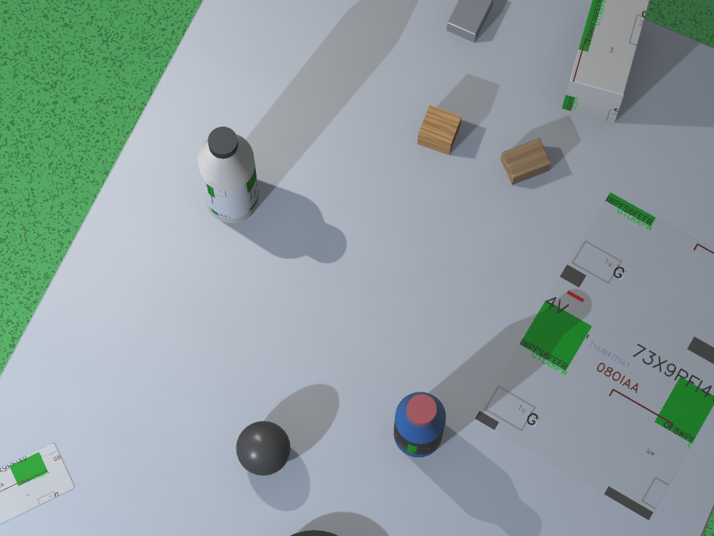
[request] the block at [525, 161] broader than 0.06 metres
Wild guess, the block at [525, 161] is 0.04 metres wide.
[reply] no
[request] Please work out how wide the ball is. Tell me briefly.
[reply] In reality, the ball is 0.06 metres wide.
